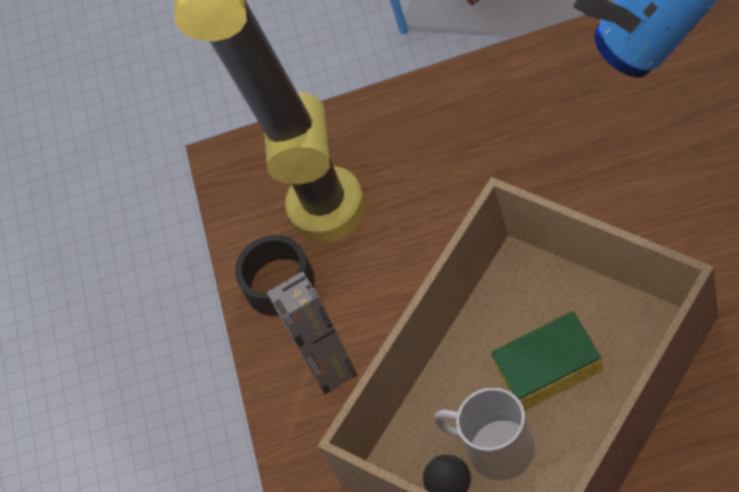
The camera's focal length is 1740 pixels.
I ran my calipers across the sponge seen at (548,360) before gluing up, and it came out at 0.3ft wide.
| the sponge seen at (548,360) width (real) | 0.3ft. |
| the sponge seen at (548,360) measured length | 0.4ft. |
